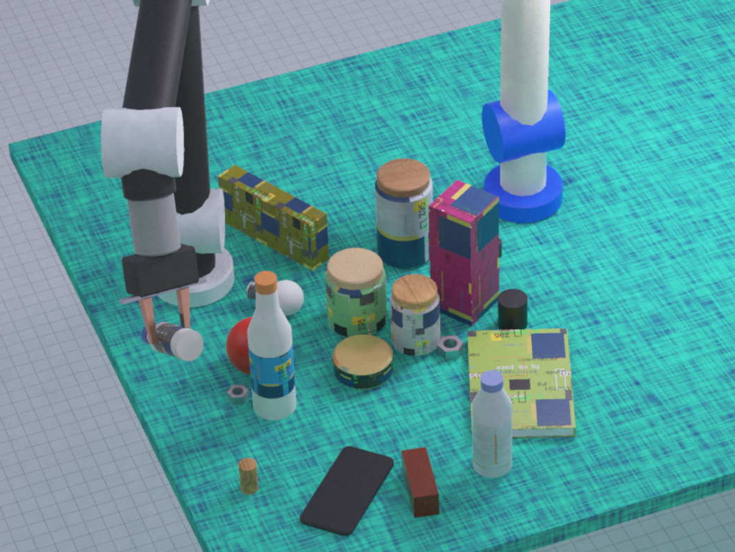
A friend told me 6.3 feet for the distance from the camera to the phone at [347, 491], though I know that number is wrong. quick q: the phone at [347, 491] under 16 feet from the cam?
Yes
